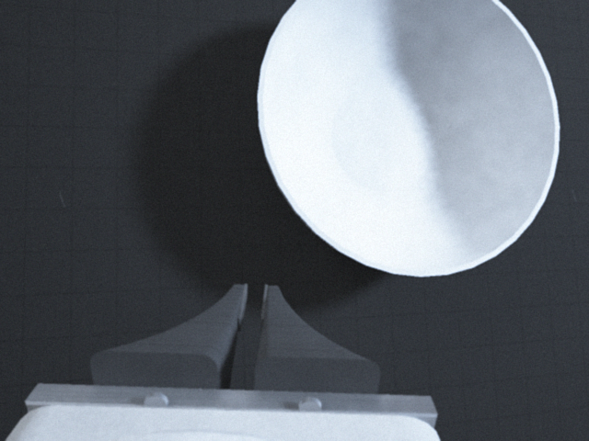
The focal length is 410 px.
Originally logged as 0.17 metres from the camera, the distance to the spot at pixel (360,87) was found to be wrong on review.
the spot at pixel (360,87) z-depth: 0.3 metres.
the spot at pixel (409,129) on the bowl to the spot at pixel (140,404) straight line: 0.27 metres.
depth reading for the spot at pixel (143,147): 0.27 metres.
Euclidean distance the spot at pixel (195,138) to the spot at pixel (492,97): 0.21 metres.
